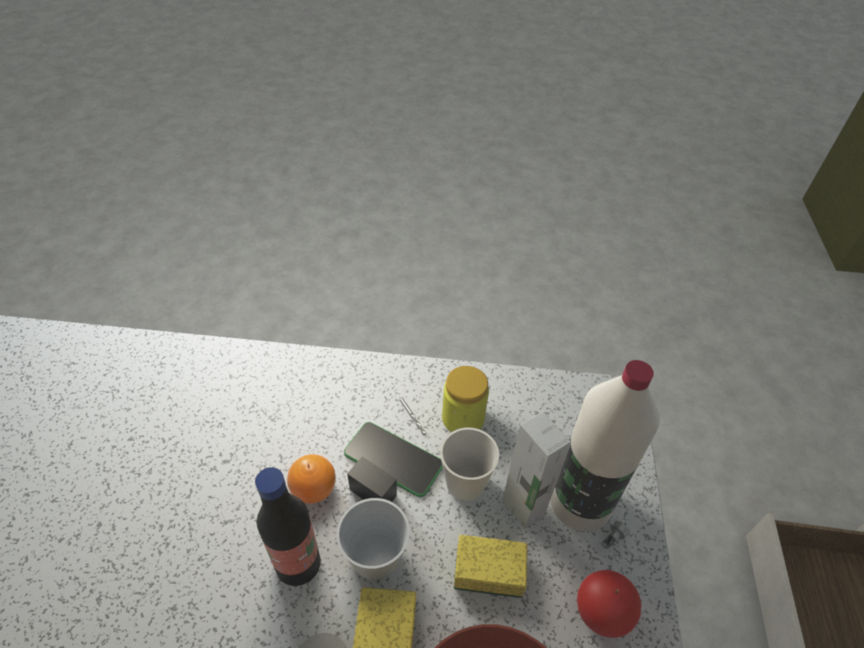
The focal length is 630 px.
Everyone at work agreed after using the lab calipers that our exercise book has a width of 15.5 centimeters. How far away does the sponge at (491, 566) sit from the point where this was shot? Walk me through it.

Actual size ≈ 9.0 cm
Opposite edges: (456, 562), (526, 570)
Size in the image = √((526 − 456)² + (570 − 562)²) = 70 px
Depth = focal length × actual size ÷ size in the image = 630 × 9.0 ÷ 70 = 81.0 cm
